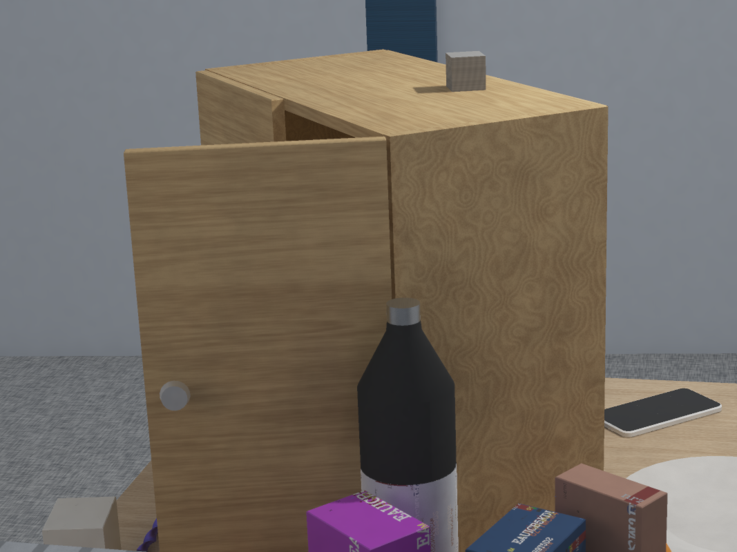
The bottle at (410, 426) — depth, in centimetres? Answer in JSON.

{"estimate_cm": 125}

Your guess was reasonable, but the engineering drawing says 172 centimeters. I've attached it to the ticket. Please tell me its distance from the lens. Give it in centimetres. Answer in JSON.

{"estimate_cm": 172}

